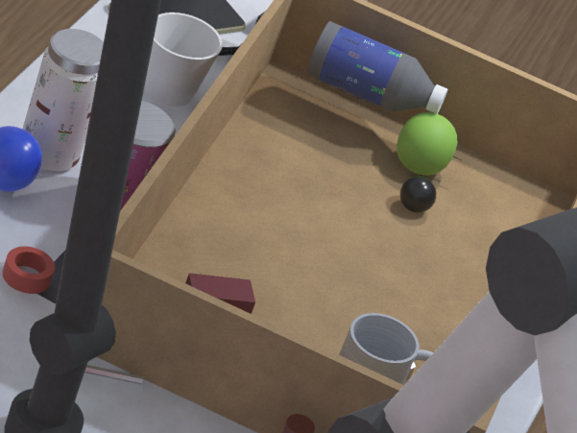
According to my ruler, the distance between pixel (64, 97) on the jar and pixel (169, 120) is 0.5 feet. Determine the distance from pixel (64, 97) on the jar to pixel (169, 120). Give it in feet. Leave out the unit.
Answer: 0.5
